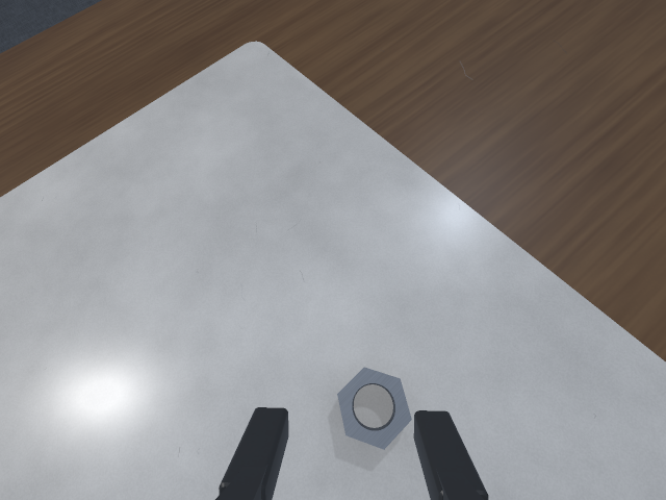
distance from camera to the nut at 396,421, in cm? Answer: about 12.8 cm
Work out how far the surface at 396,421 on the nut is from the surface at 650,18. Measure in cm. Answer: about 29.4 cm
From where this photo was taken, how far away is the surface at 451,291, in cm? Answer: about 15.9 cm
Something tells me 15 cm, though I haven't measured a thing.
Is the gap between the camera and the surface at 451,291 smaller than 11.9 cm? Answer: no
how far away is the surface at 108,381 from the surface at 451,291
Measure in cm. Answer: about 16.5 cm
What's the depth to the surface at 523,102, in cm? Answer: about 20 cm
